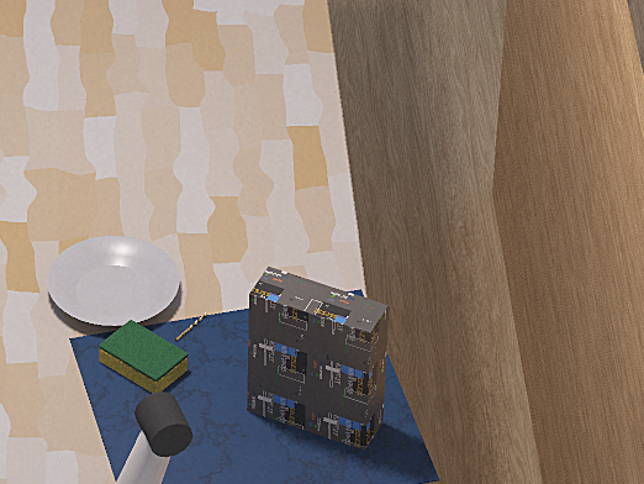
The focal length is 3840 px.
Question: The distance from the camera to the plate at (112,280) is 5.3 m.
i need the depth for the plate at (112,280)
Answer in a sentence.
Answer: Seen from the camera, the plate at (112,280) lies at a depth of 5.3 m.

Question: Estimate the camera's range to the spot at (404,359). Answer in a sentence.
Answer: Measured from the camera, the spot at (404,359) is 6.41 m away.

